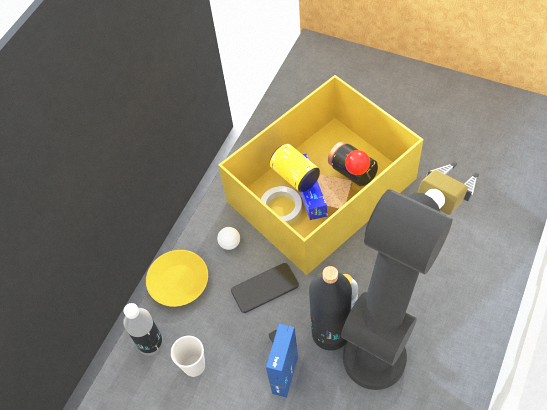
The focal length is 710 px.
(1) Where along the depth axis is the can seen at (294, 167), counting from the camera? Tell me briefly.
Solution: I'd say 171 centimeters.
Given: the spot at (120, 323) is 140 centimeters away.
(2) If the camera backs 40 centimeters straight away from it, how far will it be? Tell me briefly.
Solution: Going by the figure you gave, it's 180 centimeters.
